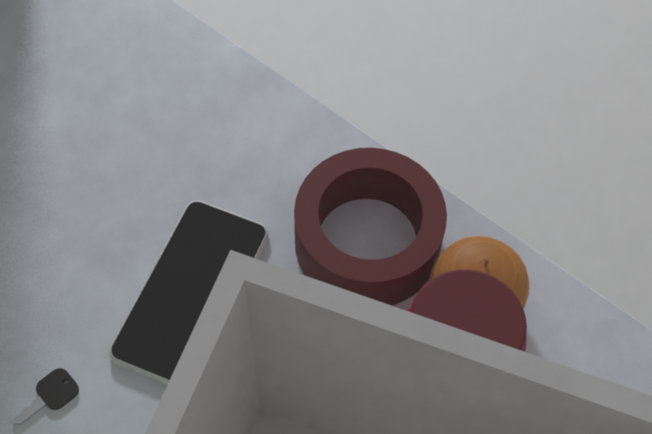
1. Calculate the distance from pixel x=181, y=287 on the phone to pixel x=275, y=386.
about 13.4cm
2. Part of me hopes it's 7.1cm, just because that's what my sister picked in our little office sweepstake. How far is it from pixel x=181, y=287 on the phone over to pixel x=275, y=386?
about 13.4cm
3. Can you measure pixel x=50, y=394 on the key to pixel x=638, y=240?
about 119.9cm
